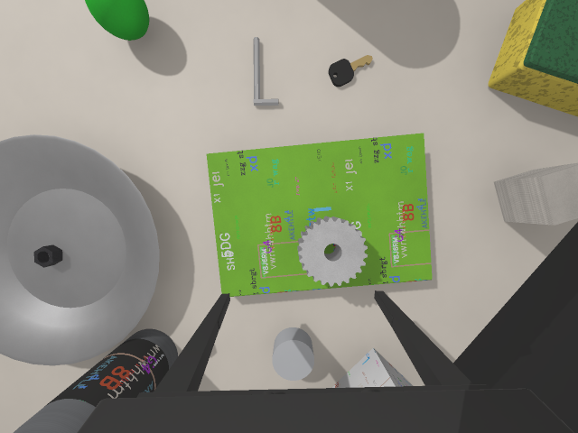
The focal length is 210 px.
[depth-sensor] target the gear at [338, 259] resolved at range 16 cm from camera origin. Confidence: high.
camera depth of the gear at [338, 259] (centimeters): 16
